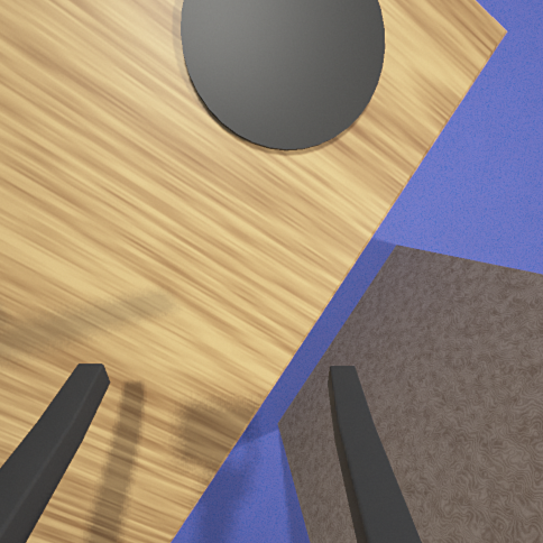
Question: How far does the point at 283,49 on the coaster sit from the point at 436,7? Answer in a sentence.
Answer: The direct distance between the point at 283,49 on the coaster and the point at 436,7 works out to 3.1 inches.

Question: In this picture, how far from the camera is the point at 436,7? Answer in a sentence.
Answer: The z-distance from the camera to the point at 436,7 is 7 inches.

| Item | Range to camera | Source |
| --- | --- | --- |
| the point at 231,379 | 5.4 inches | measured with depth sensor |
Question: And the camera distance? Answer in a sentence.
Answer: The z-distance from the camera to the point at 231,379 is 5.4 inches.

